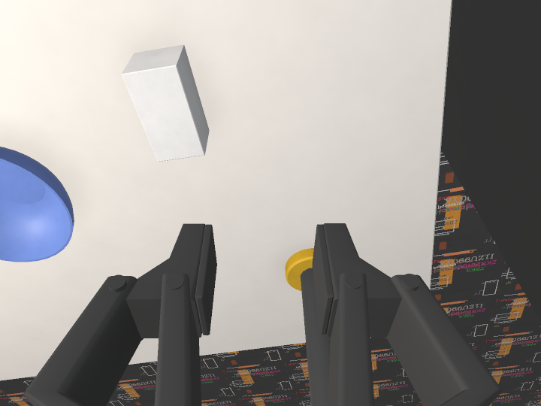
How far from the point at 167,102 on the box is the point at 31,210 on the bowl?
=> 29.8 cm
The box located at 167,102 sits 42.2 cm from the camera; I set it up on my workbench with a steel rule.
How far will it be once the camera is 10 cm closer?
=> 32.2 cm
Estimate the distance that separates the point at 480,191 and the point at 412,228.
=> 44.2 cm
